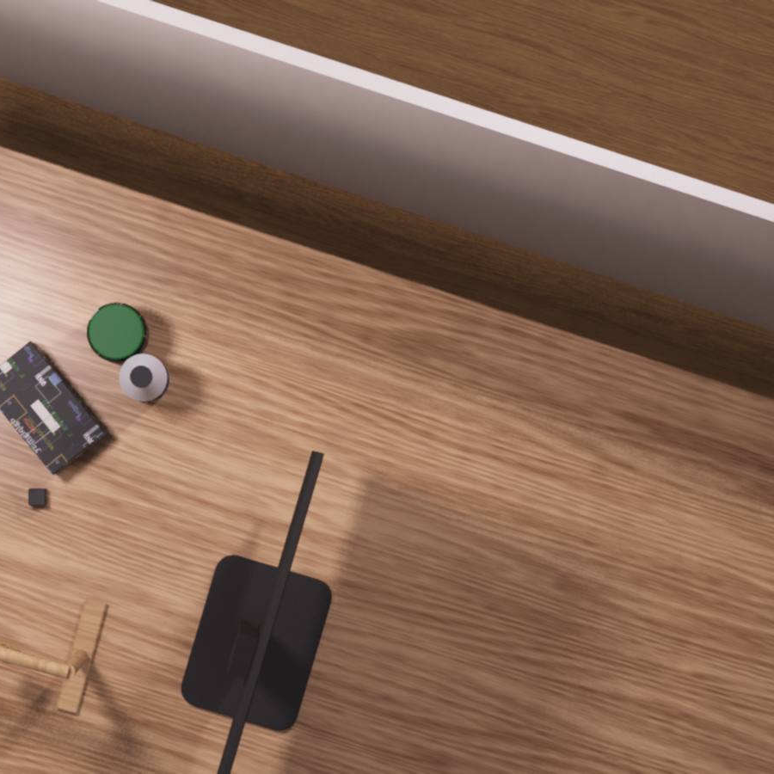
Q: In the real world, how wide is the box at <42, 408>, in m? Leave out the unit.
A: 0.1
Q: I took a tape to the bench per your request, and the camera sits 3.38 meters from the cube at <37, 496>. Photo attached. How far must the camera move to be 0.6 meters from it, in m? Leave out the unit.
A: 2.78
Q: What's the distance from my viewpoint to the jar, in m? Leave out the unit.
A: 3.3
